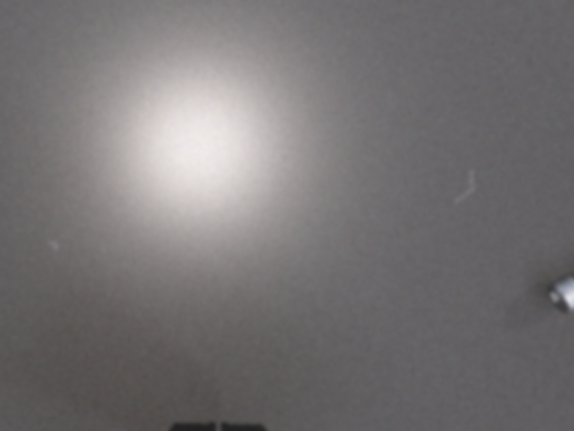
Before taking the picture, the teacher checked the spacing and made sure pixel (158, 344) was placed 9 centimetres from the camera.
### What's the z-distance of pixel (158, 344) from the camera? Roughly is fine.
9 centimetres

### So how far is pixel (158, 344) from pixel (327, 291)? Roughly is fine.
2 centimetres

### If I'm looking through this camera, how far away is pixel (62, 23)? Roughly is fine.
8 centimetres

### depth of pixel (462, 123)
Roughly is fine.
9 centimetres

